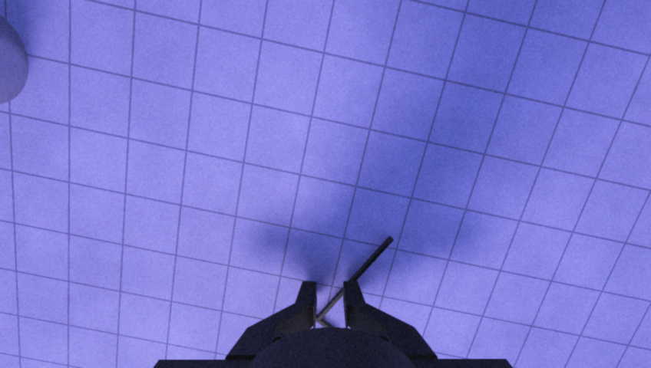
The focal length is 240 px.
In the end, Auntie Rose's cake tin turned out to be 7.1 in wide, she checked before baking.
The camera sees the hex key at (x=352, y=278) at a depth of 5.5 in.
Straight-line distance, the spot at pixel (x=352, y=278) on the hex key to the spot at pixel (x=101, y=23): 7.2 in.
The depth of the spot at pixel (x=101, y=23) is 4.7 in.
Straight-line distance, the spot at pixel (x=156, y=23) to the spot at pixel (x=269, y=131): 2.9 in.
